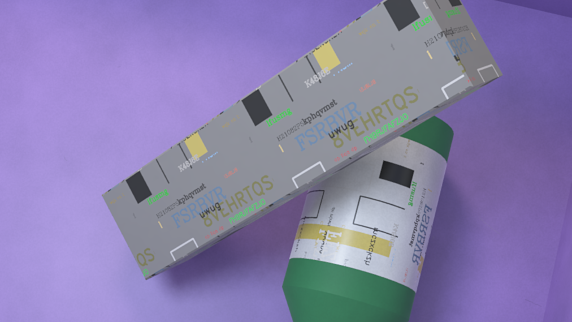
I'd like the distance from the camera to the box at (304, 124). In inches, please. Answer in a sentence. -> It's roughly 15.6 inches from the lens.
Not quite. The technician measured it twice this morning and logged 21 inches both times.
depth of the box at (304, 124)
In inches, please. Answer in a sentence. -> The camera is 21 inches from the box at (304, 124).
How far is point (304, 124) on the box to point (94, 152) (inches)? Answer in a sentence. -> I get 8 inches.
